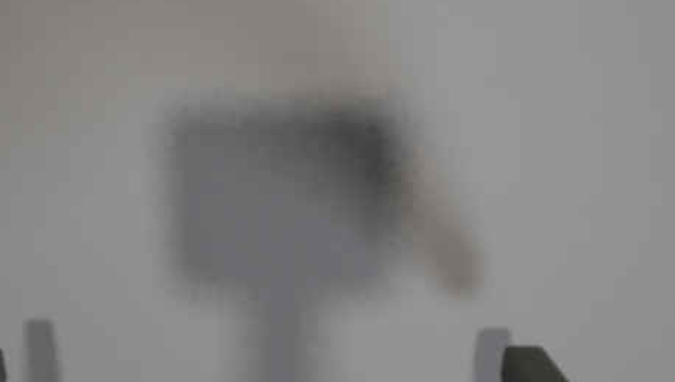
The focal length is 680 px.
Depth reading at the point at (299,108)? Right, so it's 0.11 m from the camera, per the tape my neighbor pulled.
Depth: 0.11 m.
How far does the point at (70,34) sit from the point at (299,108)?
Straight line: 0.039 m.
